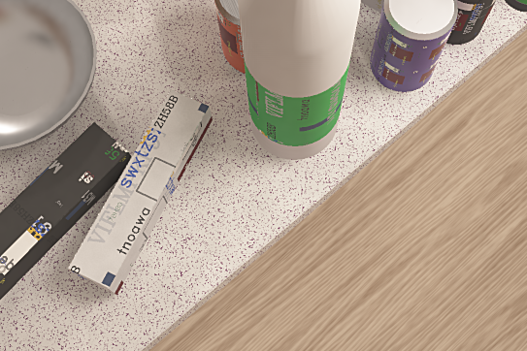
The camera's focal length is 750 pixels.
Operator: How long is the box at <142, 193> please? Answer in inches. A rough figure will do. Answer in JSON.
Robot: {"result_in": 7}
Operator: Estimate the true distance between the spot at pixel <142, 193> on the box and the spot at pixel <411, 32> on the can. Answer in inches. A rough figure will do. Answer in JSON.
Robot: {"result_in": 11}
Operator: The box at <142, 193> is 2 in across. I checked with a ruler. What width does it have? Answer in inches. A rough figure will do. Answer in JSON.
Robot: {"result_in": 2}
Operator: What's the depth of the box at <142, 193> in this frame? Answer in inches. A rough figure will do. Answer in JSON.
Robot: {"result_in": 28}
